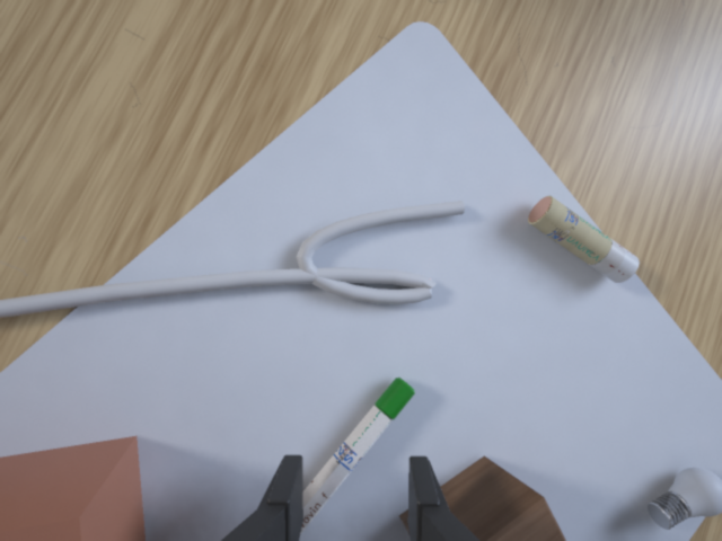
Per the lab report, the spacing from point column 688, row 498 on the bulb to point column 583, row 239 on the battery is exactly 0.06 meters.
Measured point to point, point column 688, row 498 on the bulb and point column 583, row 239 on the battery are 0.06 meters apart.
